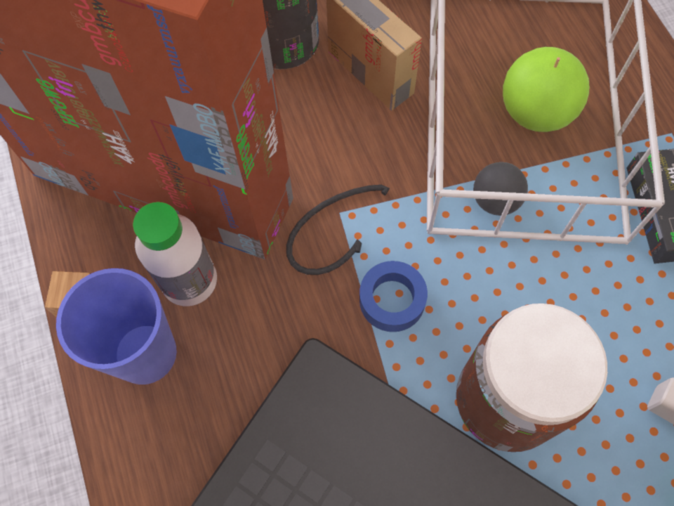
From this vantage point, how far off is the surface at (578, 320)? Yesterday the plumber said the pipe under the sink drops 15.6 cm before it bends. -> About 44.8 cm
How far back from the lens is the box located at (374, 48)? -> About 59.4 cm
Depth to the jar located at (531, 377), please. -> About 43.5 cm
